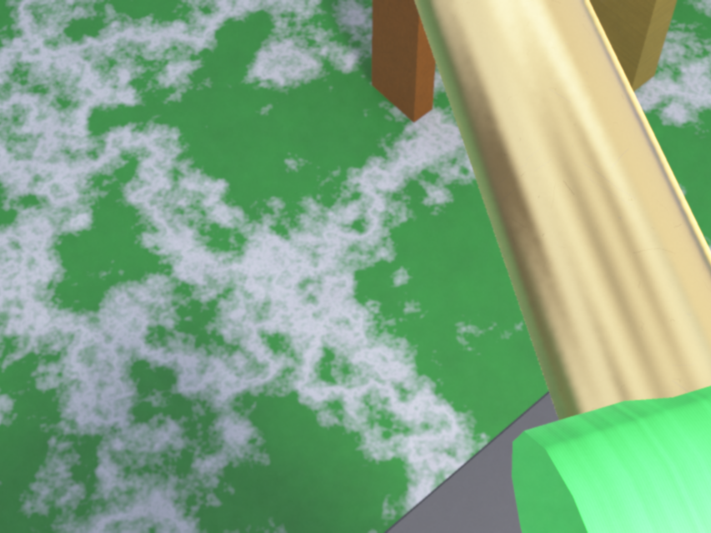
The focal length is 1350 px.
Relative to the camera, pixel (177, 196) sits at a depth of 201.9 cm.
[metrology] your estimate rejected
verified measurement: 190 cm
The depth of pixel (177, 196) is 190 cm.
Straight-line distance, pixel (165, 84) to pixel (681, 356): 175.7 cm.
